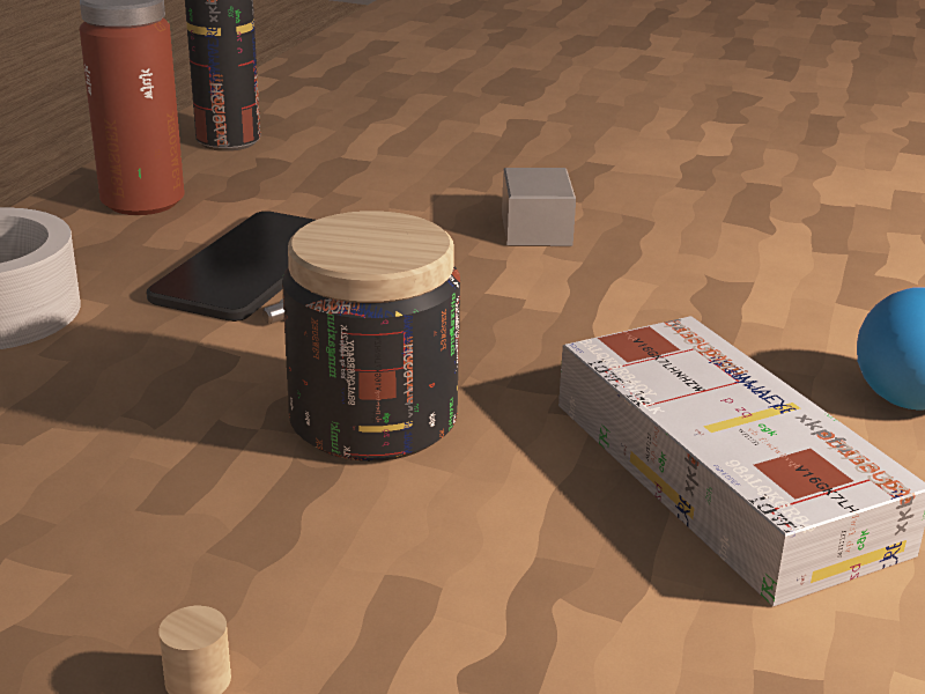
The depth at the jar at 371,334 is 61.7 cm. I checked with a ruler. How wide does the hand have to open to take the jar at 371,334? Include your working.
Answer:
Distance = 61.7 cm (from the question)
Endpoints: (285, 336), (458, 336)
Span in pixels = 458 - 285 = 173 px
Focal length ≈ 1280 px
Actual span = distance * span in pixels / focal length = 61.7 * 173 / 1280 = 8.3 cm
